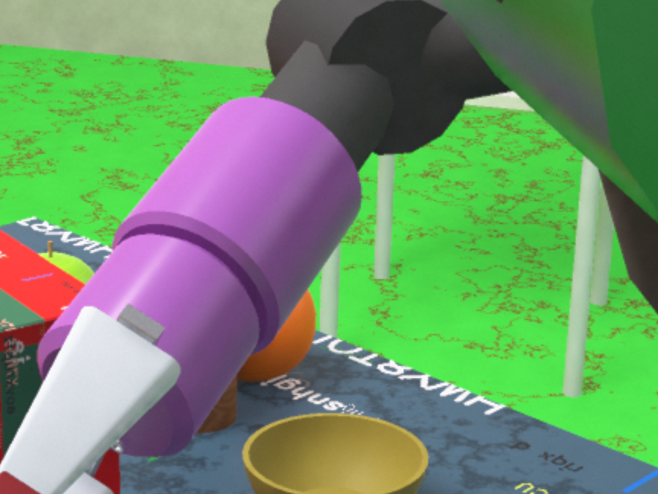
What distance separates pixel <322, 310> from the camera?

About 259.3 centimetres.

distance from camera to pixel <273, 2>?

About 424.6 centimetres.

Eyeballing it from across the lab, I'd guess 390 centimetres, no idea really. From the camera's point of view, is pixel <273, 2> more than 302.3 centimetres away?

Yes.

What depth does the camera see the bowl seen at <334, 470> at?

About 87.9 centimetres.

